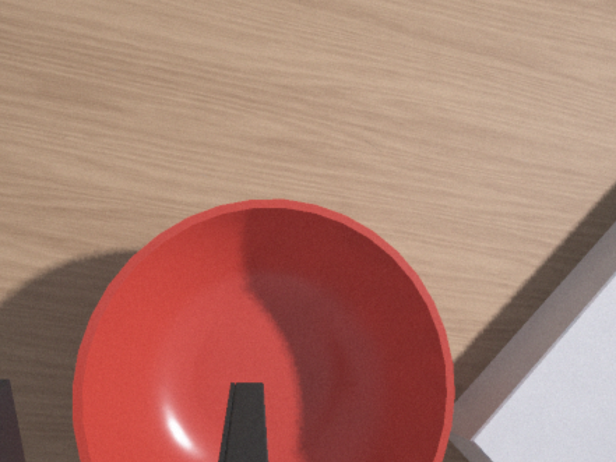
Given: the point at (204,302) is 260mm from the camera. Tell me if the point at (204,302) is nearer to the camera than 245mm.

no

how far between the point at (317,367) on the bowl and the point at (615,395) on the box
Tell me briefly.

Straight line: 148mm.

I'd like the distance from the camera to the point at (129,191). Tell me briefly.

That's 264mm.

